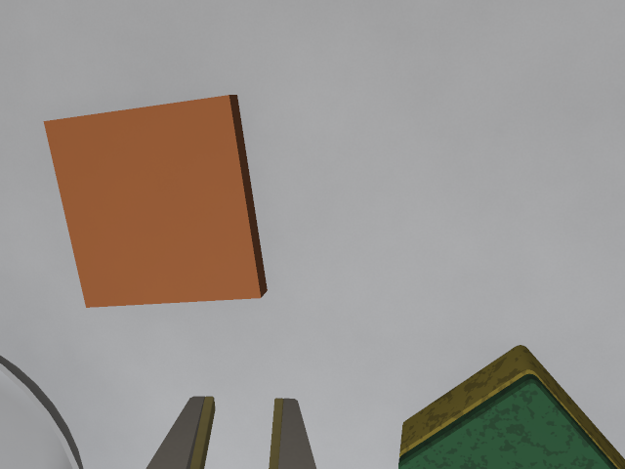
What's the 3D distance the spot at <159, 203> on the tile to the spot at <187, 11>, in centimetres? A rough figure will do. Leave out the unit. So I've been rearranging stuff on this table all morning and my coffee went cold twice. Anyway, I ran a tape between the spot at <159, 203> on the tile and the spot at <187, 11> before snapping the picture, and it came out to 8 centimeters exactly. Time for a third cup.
8
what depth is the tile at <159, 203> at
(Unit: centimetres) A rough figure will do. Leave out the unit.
25
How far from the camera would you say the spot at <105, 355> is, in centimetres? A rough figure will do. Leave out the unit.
28
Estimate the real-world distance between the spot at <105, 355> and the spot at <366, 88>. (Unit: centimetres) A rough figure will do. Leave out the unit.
18
